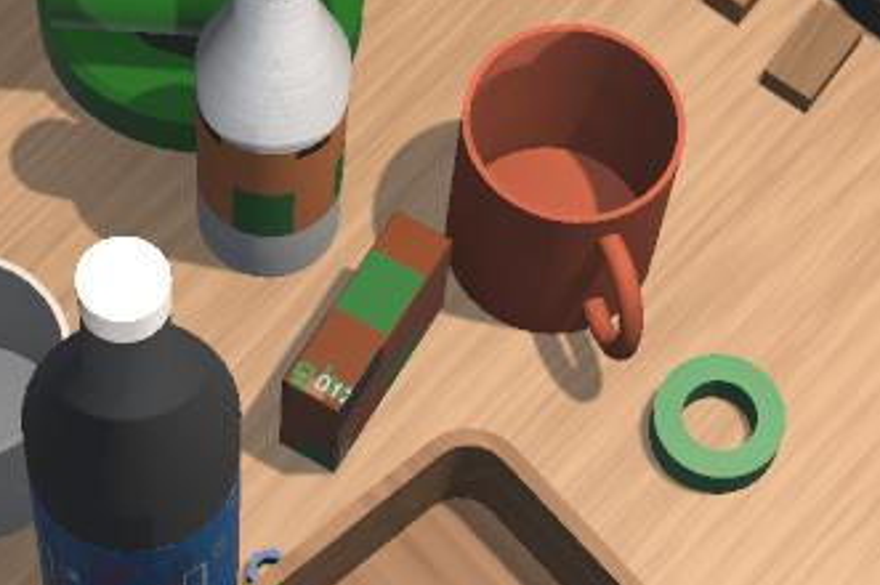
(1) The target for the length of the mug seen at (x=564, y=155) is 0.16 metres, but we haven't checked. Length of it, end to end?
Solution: 0.14 metres
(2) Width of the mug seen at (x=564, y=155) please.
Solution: 0.09 metres
